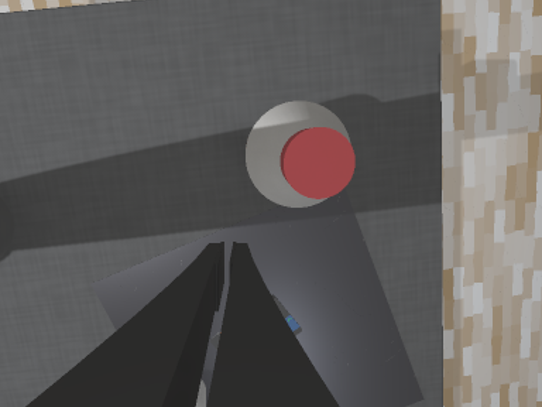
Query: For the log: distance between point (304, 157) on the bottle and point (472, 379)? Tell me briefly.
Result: Straight line: 1574 millimetres.
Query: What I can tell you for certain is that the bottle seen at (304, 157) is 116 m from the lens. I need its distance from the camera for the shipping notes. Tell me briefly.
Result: That 116 m doesn't fit this picture. I'd estimate 116 millimetres.
